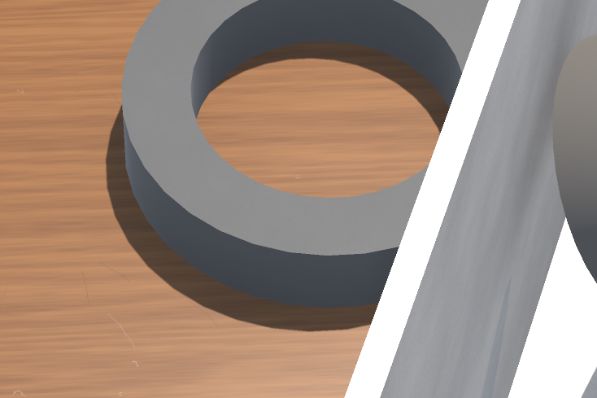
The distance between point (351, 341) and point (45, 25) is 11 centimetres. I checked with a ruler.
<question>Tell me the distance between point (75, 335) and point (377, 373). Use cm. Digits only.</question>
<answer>22</answer>
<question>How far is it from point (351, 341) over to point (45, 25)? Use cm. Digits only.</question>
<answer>11</answer>
